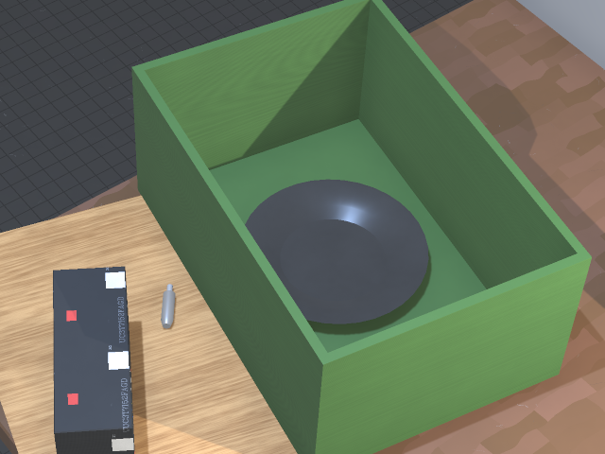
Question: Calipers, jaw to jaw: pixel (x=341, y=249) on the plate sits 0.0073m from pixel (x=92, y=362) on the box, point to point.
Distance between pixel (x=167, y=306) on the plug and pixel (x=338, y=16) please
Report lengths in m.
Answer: 0.33m

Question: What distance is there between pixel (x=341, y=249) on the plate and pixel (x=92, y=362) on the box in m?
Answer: Roughly 0.32m. The 0.0073m figure must have the wrong number or unit.

